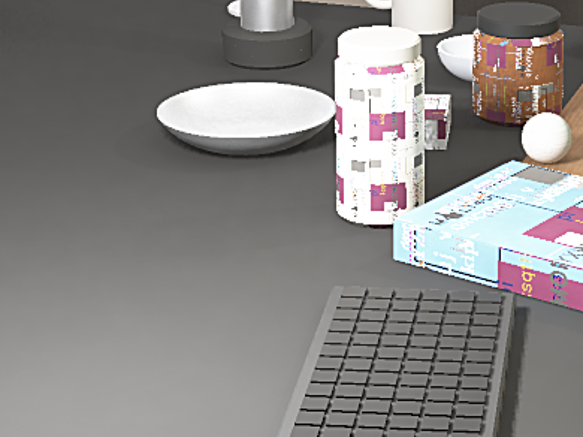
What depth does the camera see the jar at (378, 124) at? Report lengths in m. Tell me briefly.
1.47 m from the camera.
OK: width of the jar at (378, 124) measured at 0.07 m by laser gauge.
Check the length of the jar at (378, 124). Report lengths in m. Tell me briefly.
0.16 m end to end.
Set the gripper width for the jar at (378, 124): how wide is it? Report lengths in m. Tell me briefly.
0.07 m wide.
